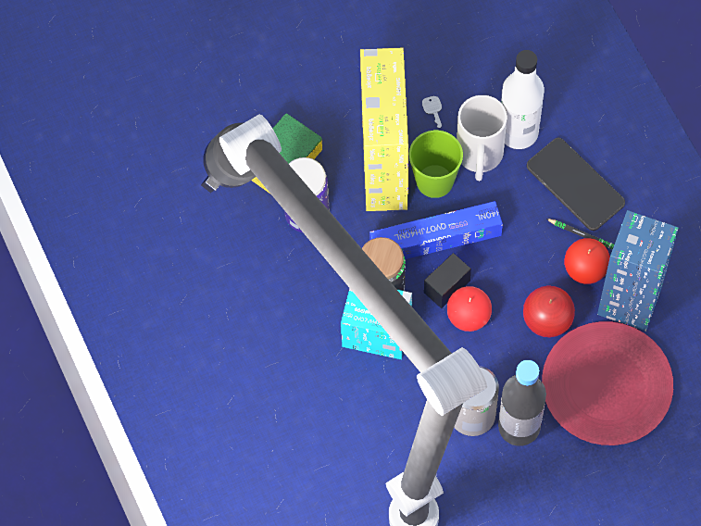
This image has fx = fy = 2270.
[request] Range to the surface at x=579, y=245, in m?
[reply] 3.29
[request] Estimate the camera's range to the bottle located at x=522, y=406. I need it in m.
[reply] 3.09
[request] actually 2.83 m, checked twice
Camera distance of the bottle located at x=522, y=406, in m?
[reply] 2.83
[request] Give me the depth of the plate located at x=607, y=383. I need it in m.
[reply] 2.99
